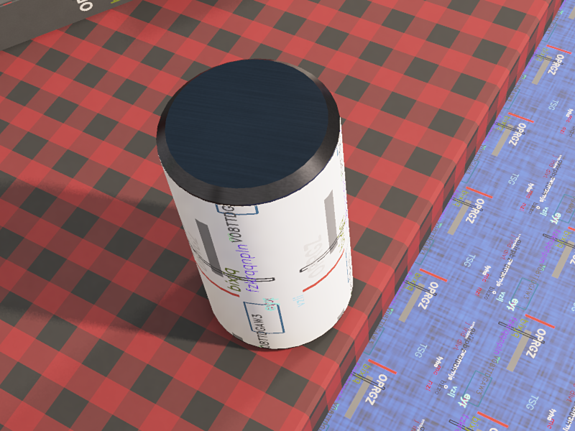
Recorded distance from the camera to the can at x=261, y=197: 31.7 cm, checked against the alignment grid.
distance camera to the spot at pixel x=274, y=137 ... 32.7 cm.
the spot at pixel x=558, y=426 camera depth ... 118.5 cm.
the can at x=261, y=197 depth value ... 31.7 cm.
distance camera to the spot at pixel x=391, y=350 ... 126.4 cm.
